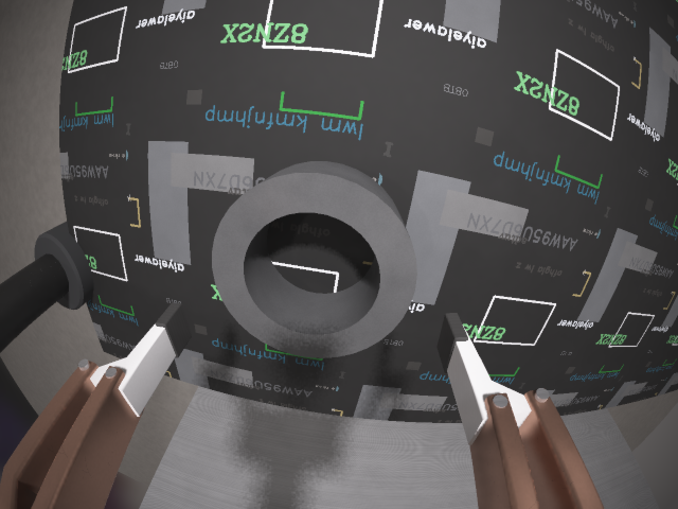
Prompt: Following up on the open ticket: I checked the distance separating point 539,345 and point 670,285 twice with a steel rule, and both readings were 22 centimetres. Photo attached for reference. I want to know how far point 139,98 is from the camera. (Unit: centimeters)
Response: Around 17.8 centimetres.

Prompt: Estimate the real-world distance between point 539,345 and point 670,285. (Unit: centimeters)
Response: 22 centimetres.

